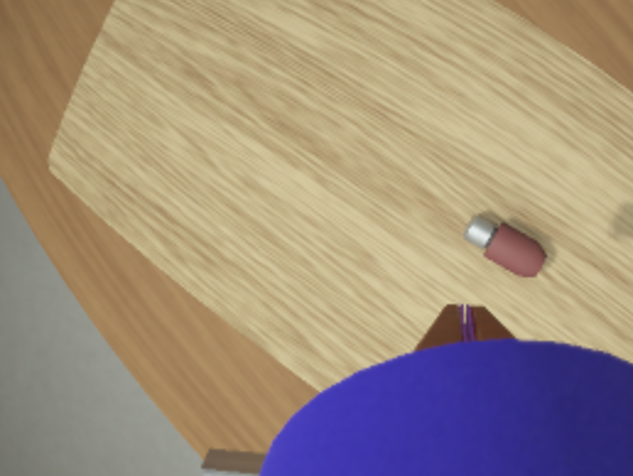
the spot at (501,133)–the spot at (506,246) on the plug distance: 2.2 inches.
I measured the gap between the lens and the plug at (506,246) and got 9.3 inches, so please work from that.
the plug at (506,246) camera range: 9.3 inches.
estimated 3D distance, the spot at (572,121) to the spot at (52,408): 72.2 inches.
